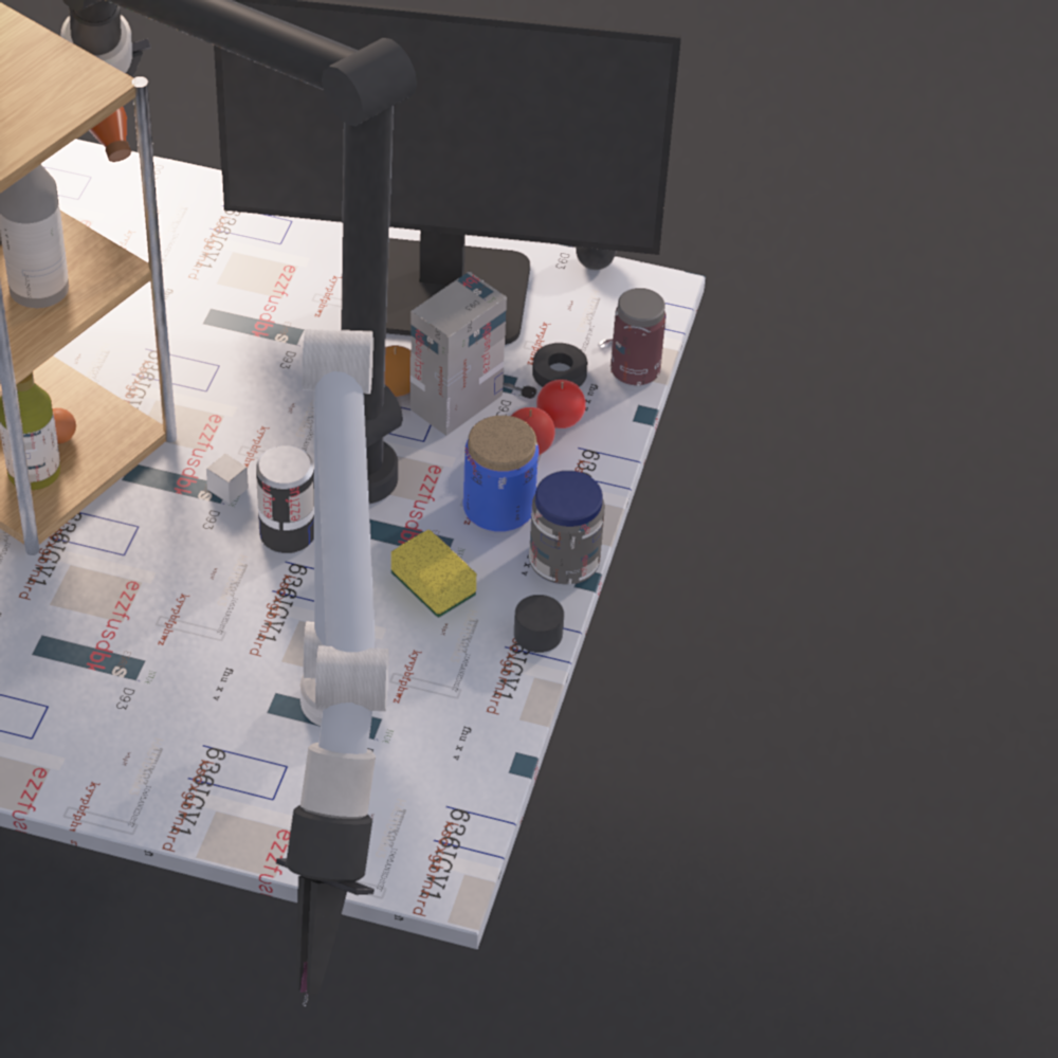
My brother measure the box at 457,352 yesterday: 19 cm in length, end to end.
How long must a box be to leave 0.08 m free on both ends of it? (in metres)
0.35

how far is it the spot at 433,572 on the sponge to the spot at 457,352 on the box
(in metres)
0.28

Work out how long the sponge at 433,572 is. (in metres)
0.1

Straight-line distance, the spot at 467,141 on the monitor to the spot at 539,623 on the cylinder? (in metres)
0.61

